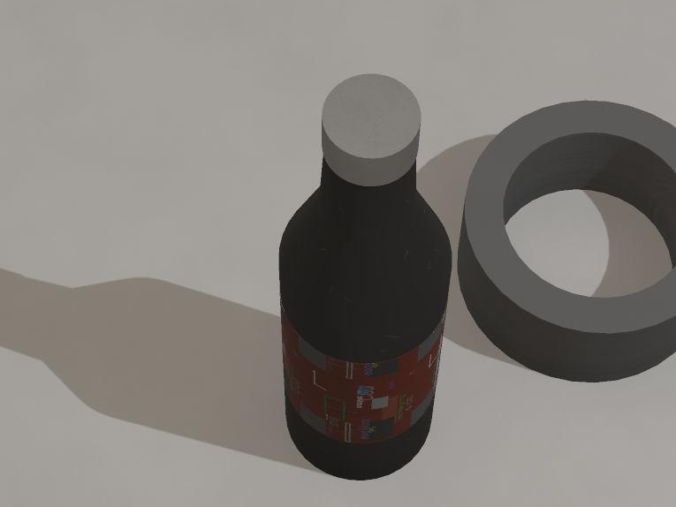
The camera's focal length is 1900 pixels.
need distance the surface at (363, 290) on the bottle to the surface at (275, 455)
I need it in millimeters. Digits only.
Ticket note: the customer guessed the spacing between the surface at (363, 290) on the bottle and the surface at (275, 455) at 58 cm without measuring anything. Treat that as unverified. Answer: 162
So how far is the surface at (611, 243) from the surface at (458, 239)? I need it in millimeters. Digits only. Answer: 65
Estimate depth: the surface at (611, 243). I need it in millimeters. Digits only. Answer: 816
